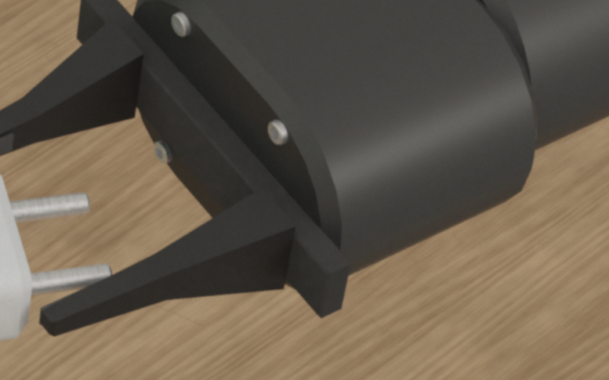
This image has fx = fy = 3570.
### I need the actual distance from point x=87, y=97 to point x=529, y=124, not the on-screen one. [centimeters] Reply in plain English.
Around 9 cm, point to point.

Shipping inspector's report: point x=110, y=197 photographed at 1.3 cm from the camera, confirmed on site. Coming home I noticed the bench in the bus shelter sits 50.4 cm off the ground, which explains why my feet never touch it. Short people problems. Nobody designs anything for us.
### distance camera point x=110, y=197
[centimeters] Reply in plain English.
I think there's been a mix-up: it looks like 248.5 cm, not 1.3 cm.

